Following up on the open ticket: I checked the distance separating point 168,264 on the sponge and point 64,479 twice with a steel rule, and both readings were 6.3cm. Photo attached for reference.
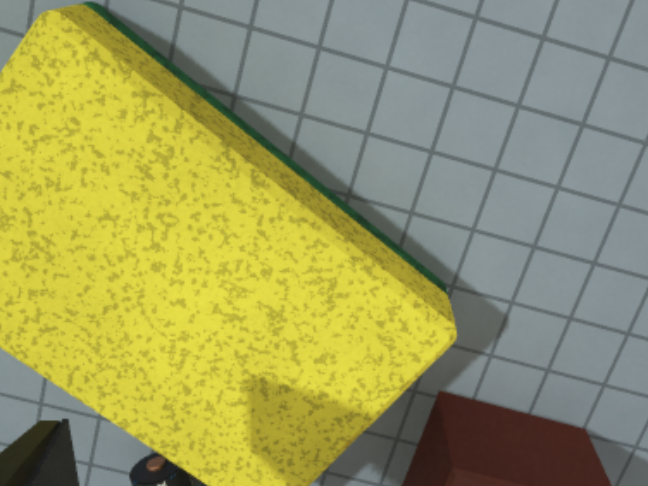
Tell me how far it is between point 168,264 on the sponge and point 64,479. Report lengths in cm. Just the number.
6.3
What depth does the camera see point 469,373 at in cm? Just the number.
25.2
